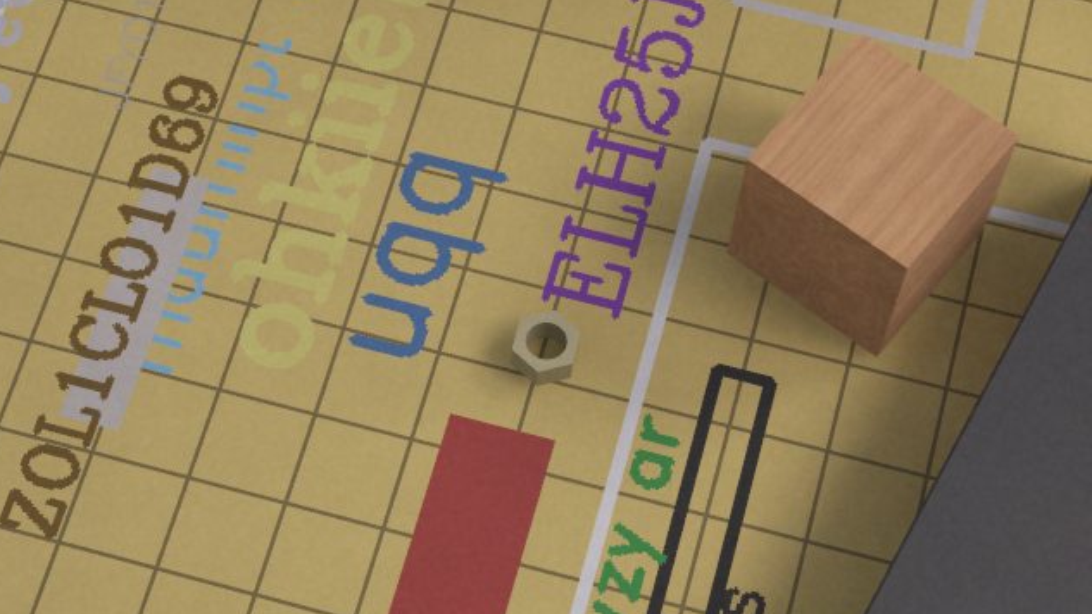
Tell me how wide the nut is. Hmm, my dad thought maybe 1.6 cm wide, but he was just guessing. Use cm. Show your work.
Depth ≈ 68.3 cm
Edges: (514, 339), (574, 356)
Size in pixels = √((574 − 514)² + (356 − 339)²) = 62 px
Focal length ≈ 2660 px
Real size = depth × size in pixels ÷ focal length = 68.3 × 62 ÷ 2660 = 1.6 cm
